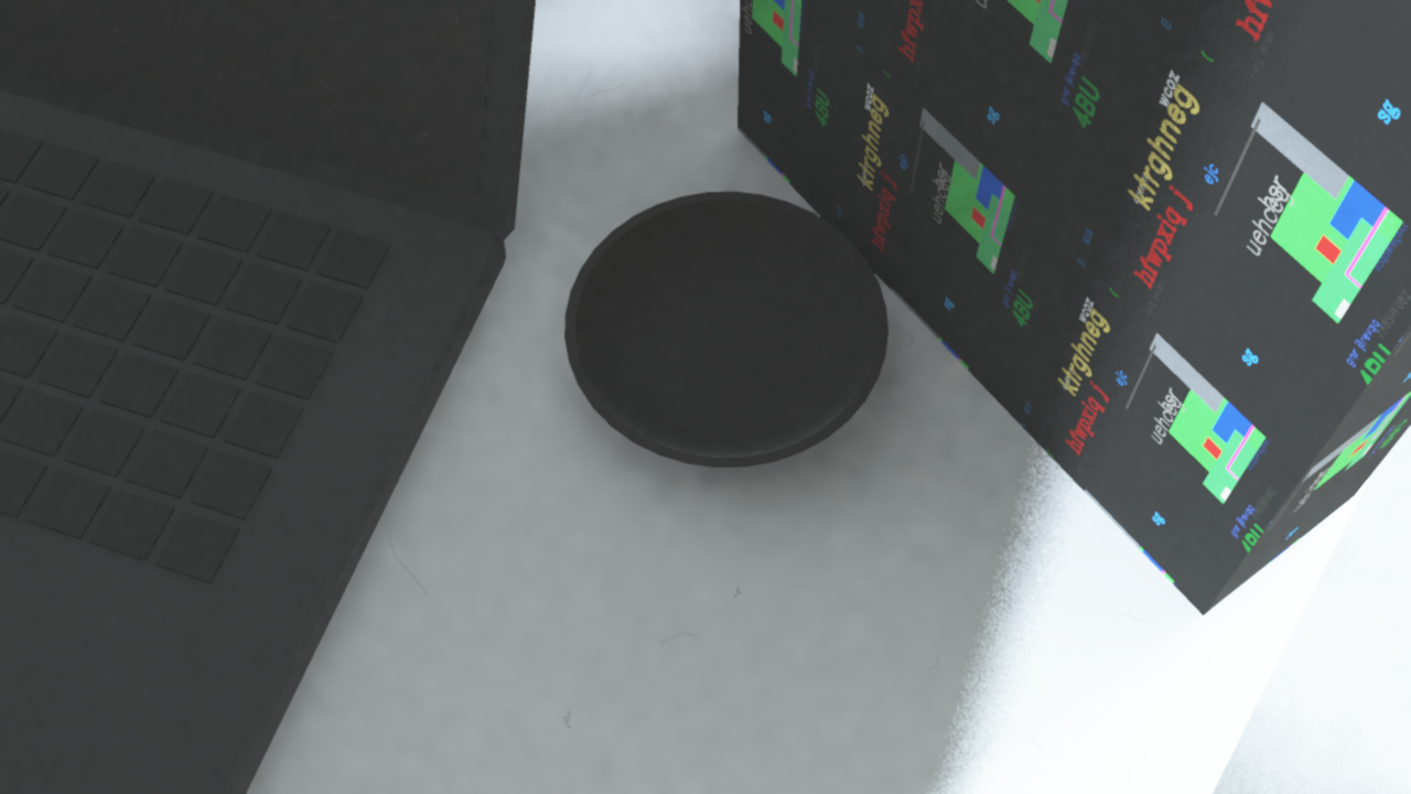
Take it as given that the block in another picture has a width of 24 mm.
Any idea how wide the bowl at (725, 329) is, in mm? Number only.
88
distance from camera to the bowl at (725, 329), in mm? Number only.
464
